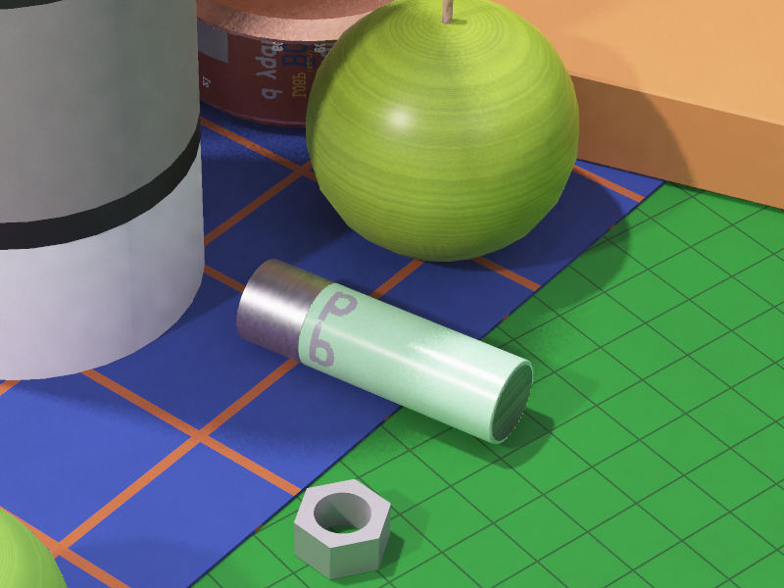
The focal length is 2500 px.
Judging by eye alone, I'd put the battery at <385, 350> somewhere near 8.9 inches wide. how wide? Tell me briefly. The battery at <385, 350> measures 0.8 inches across.
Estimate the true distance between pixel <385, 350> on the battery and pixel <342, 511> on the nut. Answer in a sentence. In the real scene, pixel <385, 350> on the battery and pixel <342, 511> on the nut are separated by 1.7 inches, point to point.
